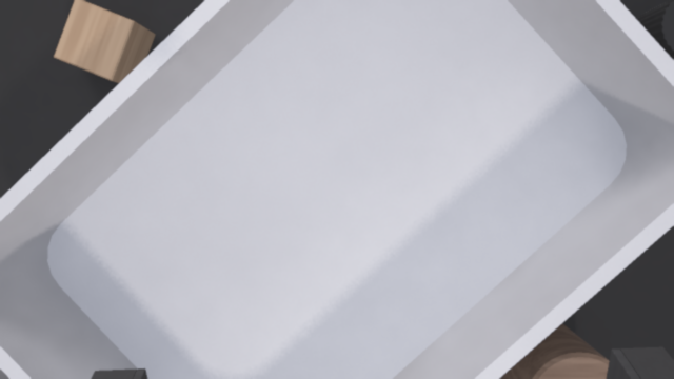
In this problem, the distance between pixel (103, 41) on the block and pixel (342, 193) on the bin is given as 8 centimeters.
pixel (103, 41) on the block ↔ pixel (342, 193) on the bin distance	8 centimeters
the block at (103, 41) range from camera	16 centimeters
